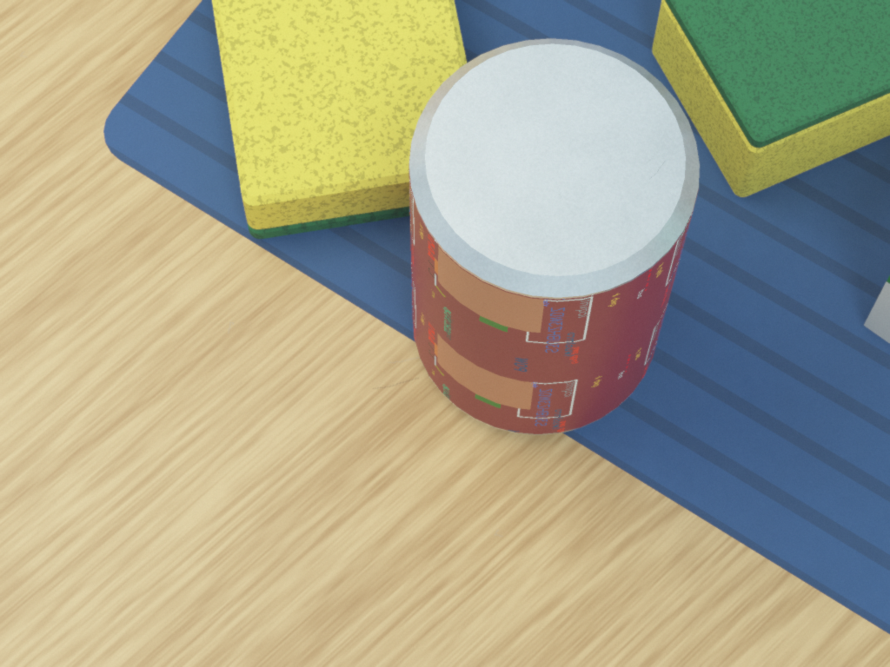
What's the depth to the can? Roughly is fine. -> 50 cm
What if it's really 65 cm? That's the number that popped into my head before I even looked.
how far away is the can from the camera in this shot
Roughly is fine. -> 50 cm
